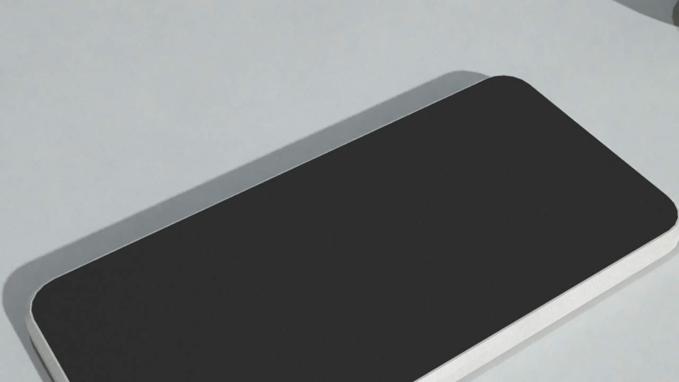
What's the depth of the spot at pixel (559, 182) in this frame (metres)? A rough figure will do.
0.26
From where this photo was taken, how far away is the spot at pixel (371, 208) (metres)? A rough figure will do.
0.25
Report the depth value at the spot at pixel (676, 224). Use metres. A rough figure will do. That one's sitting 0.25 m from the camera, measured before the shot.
0.25
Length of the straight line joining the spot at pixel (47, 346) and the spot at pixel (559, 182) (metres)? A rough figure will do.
0.13
